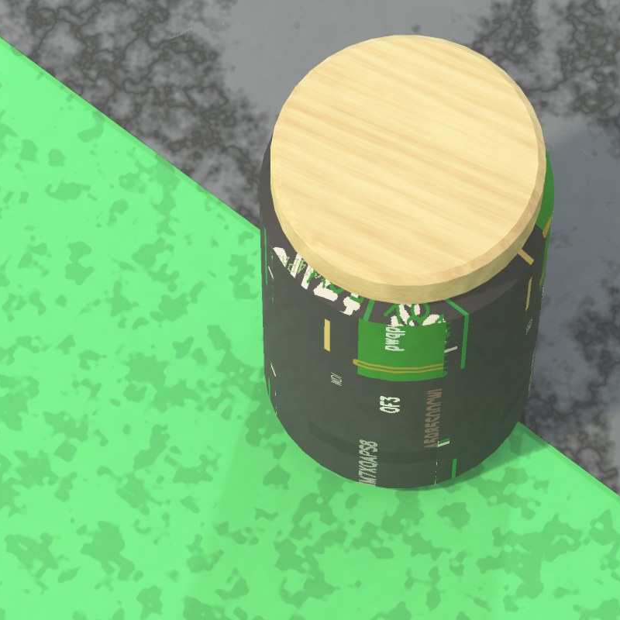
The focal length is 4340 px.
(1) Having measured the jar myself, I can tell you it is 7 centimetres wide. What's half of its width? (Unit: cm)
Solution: 3.5 centimetres
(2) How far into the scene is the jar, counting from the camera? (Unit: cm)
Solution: 102.4 centimetres
